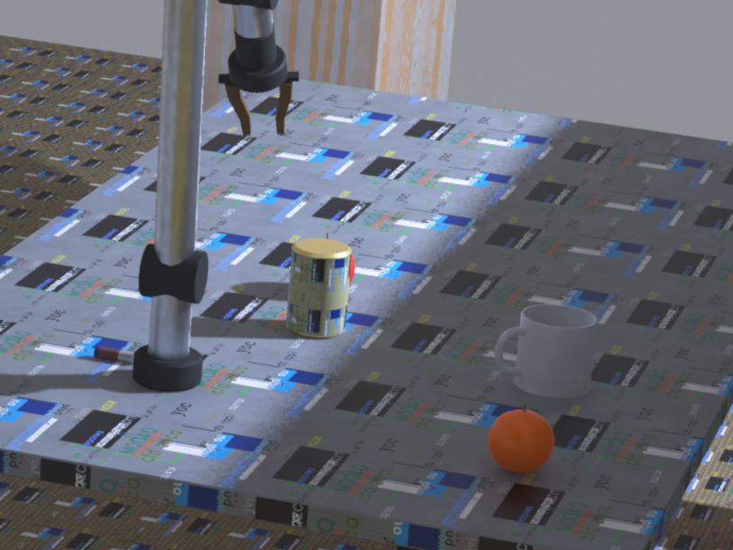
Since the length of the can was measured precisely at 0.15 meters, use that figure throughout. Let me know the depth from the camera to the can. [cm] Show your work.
Physical size ≈ 15.0 cm (your figure)
Opposite edges: (314, 338), (322, 238)
Size in the image = √((322 − 314)² + (338 − 238)²) = 100 px
Focal length ≈ 3250 px
Depth = focal length × physical size ÷ size in the image = 3250 × 15.0 ÷ 100 = 487.5 cm
